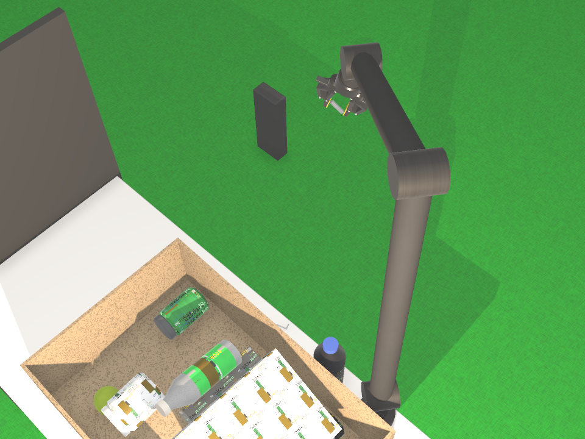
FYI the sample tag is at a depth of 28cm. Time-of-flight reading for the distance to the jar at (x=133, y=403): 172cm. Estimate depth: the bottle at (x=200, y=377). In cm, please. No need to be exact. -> 168
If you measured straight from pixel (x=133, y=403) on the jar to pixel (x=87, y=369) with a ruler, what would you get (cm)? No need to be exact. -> 25
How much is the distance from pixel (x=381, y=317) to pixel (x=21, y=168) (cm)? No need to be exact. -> 109
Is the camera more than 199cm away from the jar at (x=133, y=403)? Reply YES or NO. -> NO.
